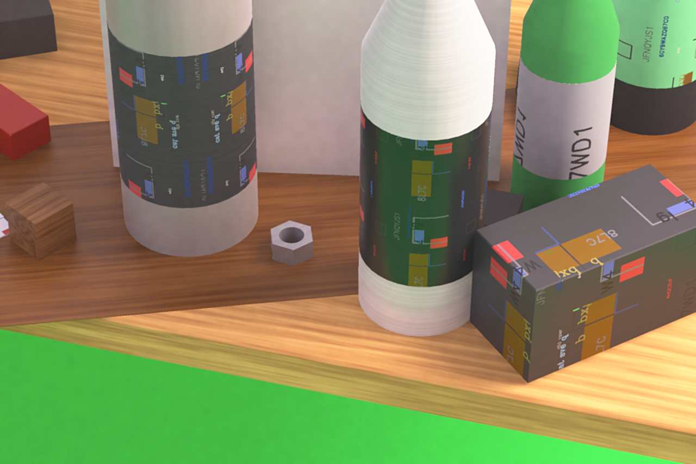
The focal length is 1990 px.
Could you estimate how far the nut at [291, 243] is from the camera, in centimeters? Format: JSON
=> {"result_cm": 128}
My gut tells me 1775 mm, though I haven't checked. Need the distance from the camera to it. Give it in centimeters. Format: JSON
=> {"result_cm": 128}
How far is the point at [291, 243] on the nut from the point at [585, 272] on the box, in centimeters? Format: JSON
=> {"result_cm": 21.9}
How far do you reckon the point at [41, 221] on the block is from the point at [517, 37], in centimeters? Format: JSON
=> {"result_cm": 40.8}
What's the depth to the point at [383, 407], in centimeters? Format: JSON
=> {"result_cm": 203.7}
